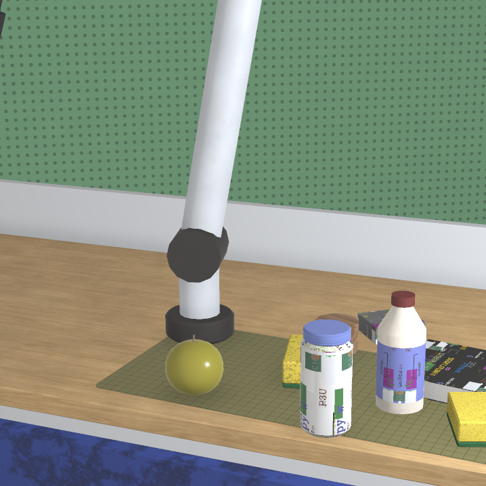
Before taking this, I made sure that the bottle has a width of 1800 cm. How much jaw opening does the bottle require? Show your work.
1800 cm can't be right, so I'll go by the picture.
Depth ≈ 144.7 cm
Edge pixels: (377, 351), (425, 353)
Apparent size = √((425 − 377)² + (353 − 351)²) = 48 px
Focal length ≈ 1130 px
True size = depth × apparent size / focal length = 144.7 × 48 / 1130 = 6.1 cm
